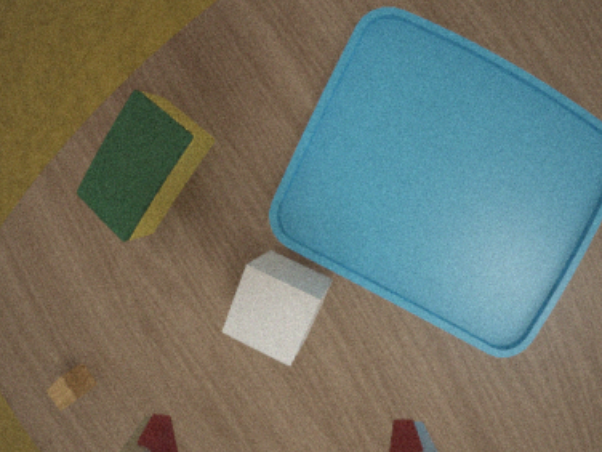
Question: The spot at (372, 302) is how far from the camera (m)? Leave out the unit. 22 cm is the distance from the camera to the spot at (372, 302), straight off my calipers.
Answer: 0.22

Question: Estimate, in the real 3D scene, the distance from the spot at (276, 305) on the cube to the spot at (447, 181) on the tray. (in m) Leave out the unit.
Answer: 0.106

